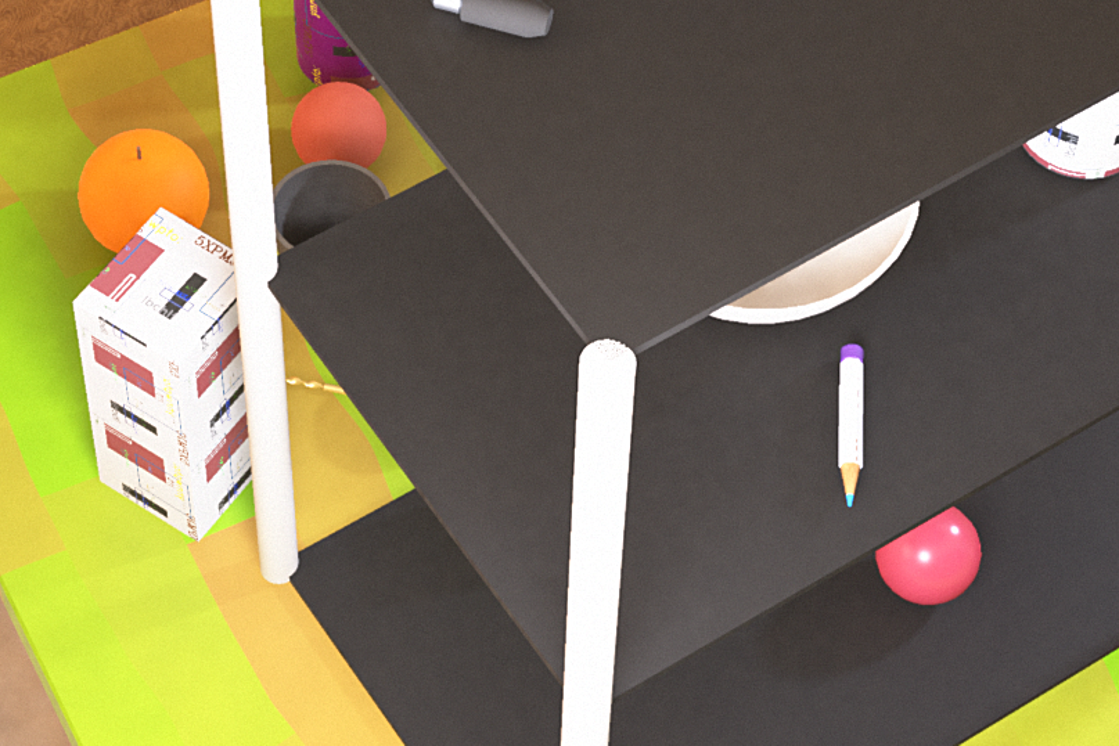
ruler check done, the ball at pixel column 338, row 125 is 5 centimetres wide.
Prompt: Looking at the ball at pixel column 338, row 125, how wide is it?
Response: 5 centimetres.

